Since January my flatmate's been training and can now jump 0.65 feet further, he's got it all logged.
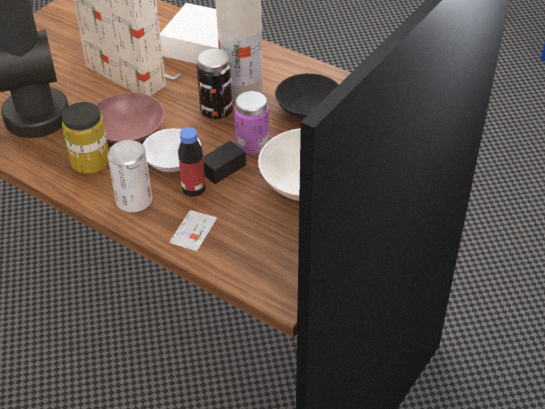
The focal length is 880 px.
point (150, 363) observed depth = 7 feet.
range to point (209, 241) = 5 feet.
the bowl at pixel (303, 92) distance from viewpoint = 6 feet.
